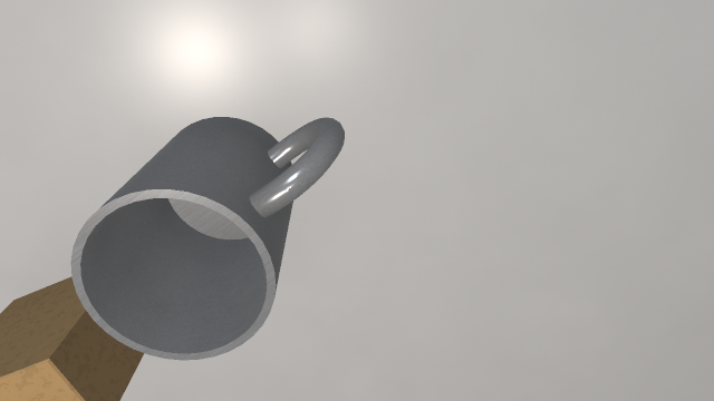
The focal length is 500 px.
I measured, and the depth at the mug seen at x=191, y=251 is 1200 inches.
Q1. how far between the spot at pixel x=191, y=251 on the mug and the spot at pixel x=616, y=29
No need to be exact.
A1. 9 inches.

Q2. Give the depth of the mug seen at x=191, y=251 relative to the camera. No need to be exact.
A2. About 9 inches, going by the photo. Is 1200 inches a typo?

